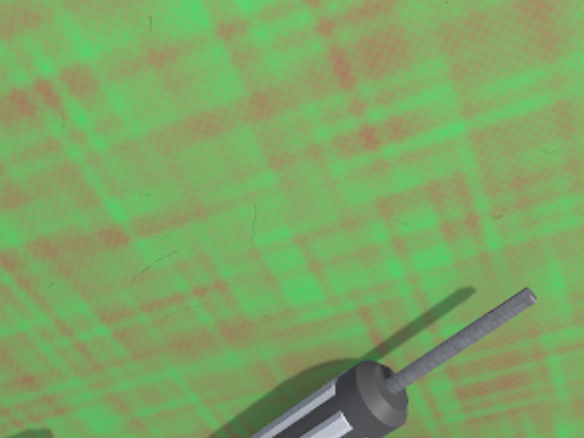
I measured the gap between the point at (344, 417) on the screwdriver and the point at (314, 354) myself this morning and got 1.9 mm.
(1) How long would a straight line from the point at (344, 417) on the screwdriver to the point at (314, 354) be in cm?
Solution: It looks closer to 1.9 cm, so I'd double-check that 1.9 mm.
